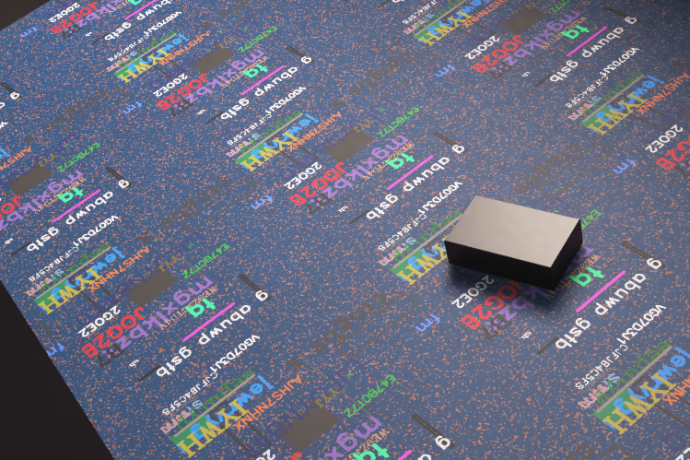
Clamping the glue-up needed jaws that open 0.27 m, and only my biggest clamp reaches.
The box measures 0.063 m across.
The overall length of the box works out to 0.102 m.
